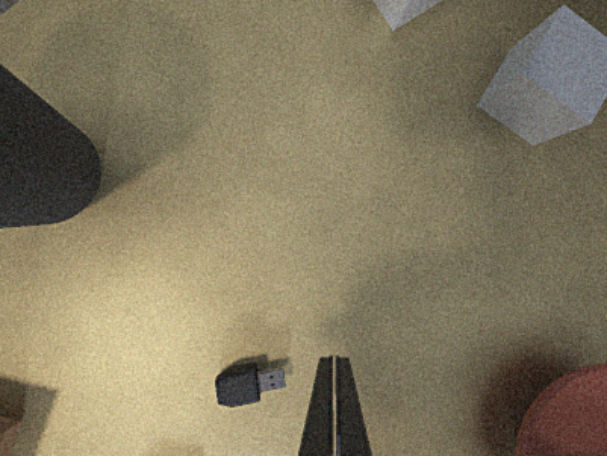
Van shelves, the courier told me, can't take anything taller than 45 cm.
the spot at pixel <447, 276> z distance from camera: 19.1 cm
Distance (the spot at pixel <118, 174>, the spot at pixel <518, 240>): 20.2 cm
